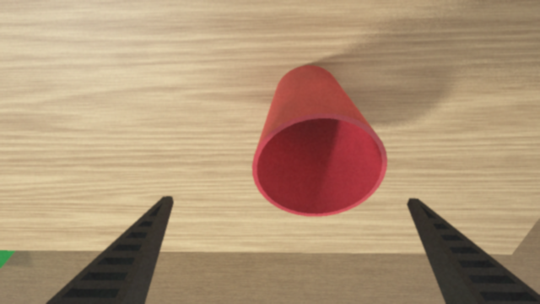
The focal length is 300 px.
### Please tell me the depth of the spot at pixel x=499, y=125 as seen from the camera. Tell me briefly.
279mm or so.

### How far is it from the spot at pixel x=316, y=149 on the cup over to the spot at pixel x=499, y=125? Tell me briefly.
Around 180mm, point to point.

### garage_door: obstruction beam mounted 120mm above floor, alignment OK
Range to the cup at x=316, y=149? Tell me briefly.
252mm, roughly.

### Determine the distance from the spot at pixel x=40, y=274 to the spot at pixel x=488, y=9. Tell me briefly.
2369mm

